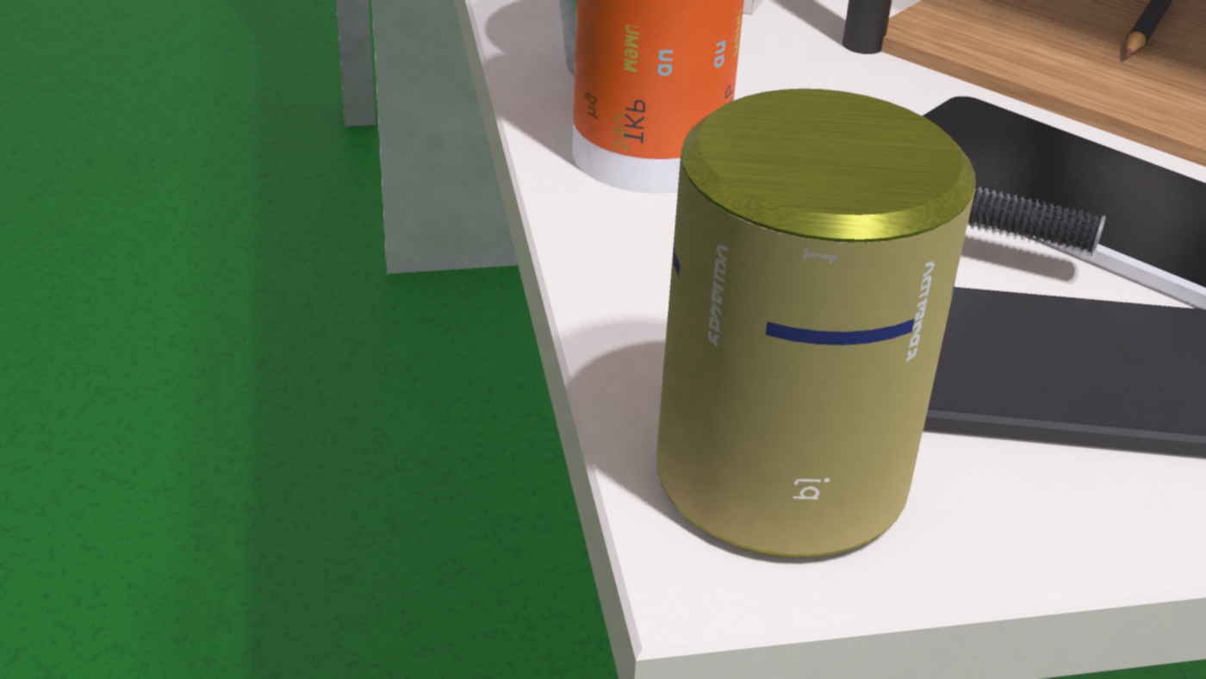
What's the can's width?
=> 71mm
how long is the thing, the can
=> 126mm
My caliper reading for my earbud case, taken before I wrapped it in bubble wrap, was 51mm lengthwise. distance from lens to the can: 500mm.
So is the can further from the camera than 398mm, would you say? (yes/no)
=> yes
